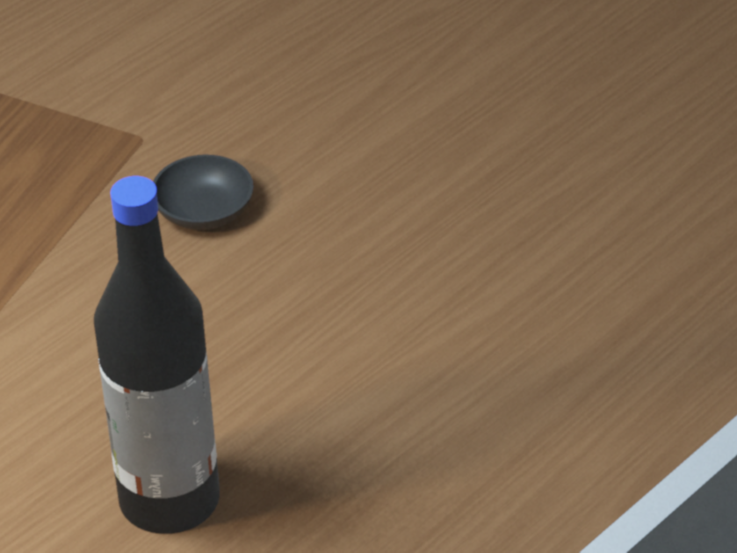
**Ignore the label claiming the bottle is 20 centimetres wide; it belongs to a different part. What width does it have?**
7 centimetres

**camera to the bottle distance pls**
158 centimetres

